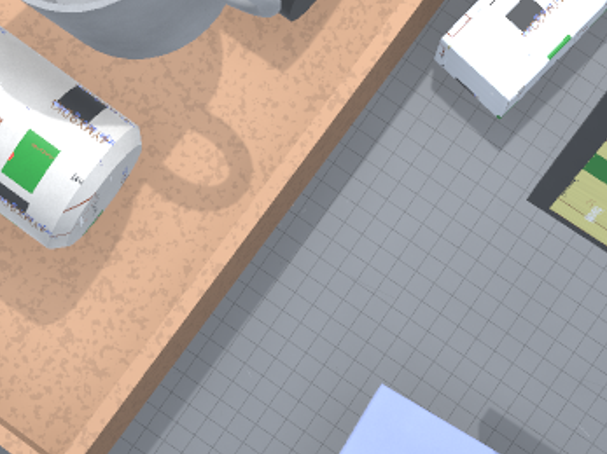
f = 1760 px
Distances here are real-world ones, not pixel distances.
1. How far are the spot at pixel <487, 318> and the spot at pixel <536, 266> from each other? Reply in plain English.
The straight-line distance between the spot at pixel <487, 318> and the spot at pixel <536, 266> is 3.4 cm.
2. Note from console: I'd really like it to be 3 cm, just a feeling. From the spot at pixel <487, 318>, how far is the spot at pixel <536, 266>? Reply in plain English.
A straight line from the spot at pixel <487, 318> to the spot at pixel <536, 266> would be 3.4 cm long.
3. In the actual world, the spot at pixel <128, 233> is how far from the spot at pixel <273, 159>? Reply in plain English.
Taking depth into account, the spot at pixel <128, 233> and the spot at pixel <273, 159> are 7.7 cm apart.
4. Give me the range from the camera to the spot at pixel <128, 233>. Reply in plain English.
The distance between the lens and the spot at pixel <128, 233> is 83 cm.
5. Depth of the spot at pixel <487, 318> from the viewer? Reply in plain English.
Relative to the camera, the spot at pixel <487, 318> sits at a depth of 82.9 cm.
